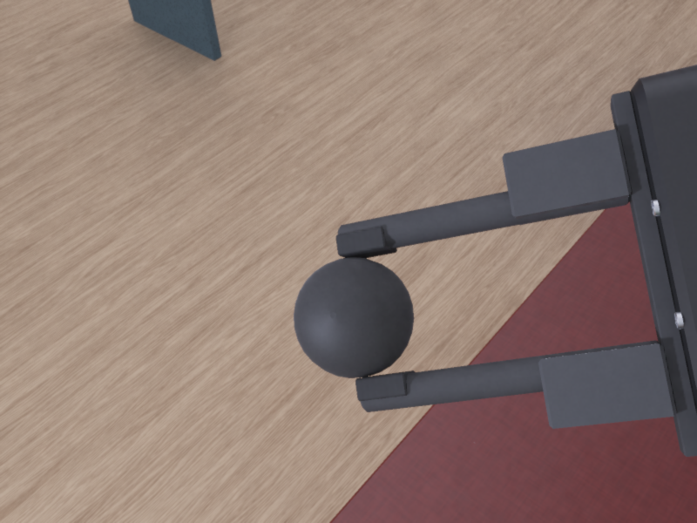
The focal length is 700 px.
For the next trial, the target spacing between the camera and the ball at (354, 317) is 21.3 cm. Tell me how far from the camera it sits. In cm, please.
22.8
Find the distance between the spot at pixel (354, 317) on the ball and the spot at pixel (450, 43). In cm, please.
211.8
